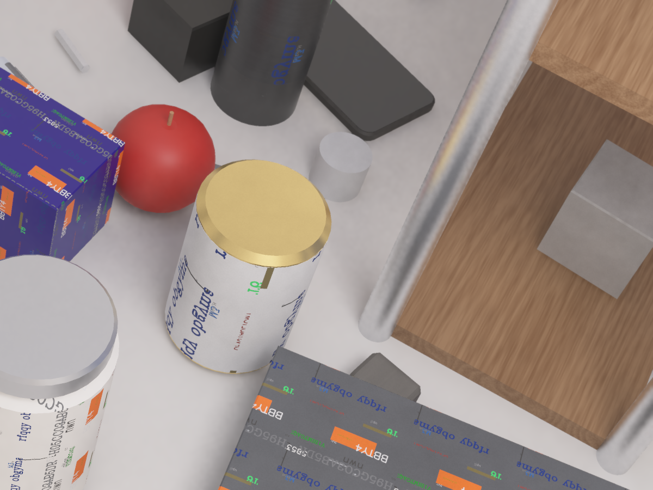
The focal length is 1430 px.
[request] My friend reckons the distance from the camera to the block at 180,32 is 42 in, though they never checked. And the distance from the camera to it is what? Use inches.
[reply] 36.6
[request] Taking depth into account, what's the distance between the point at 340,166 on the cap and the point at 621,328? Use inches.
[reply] 8.1
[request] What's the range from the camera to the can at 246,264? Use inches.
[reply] 29.2
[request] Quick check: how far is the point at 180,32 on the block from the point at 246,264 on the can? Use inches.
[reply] 9.7
